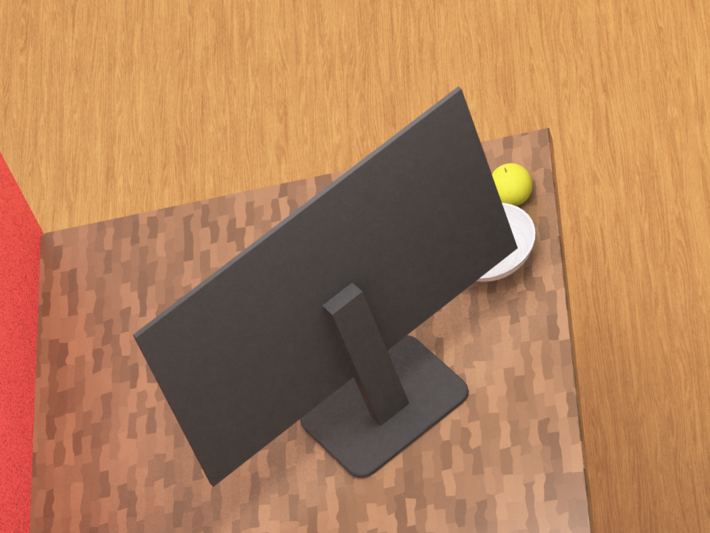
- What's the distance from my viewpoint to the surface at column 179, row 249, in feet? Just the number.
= 16
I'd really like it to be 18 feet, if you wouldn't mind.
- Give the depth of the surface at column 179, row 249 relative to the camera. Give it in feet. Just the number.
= 16
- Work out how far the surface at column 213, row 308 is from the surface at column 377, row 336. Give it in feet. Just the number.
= 1
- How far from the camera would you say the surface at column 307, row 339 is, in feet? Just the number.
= 14
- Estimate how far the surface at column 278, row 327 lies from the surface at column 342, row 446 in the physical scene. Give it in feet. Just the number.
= 1
